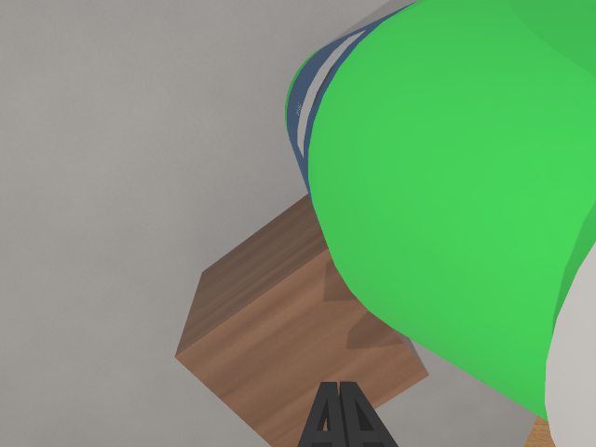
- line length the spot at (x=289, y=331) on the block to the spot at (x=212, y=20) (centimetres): 10
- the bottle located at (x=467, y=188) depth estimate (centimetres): 3
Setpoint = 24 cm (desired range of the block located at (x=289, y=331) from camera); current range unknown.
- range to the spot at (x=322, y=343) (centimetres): 11
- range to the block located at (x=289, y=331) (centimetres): 11
